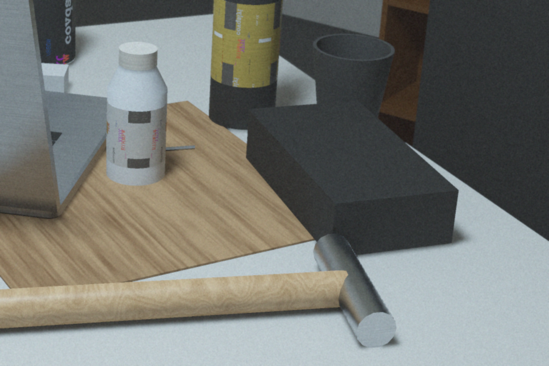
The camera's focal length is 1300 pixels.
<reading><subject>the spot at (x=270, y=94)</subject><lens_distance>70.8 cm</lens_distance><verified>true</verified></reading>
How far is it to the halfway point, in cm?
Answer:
35.4 cm
